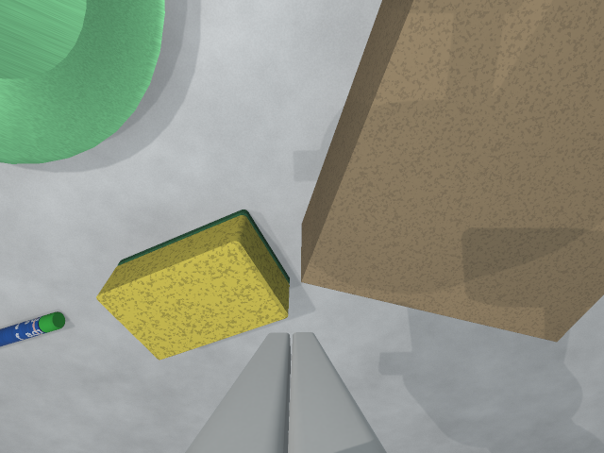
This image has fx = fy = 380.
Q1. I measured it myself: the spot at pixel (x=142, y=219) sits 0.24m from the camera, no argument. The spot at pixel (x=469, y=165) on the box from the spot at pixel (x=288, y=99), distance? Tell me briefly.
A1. Straight line: 0.097m.

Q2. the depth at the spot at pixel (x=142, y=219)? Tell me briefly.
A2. 0.24m.

